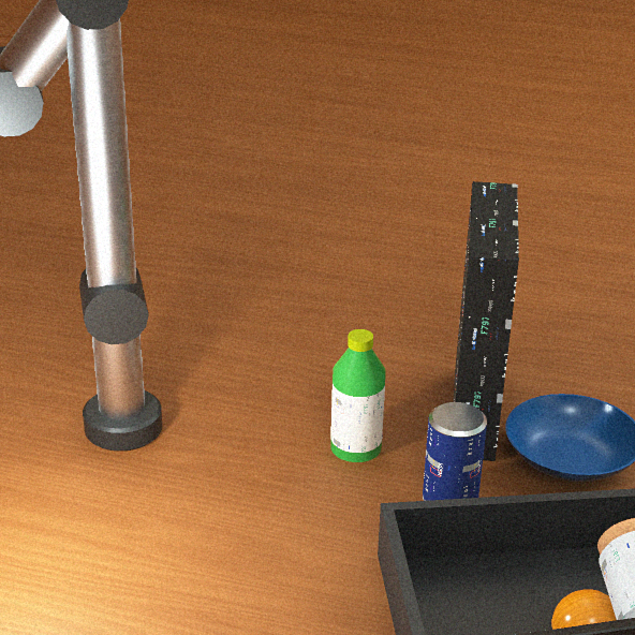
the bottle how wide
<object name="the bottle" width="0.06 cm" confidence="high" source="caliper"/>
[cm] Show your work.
0.06 cm can't be right, so I'll go by the picture.
Distance from the camera ≈ 156.4 cm
Endpoints: (333, 394), (383, 396)
Apparent size = sqrt((383 - 333)^2 + (396 - 394)^2) = 50 px
Focal length ≈ 1300 px
Actual size = distance from the camera * apparent size / focal length = 156.4 * 50 / 1300 = 6.0 cm
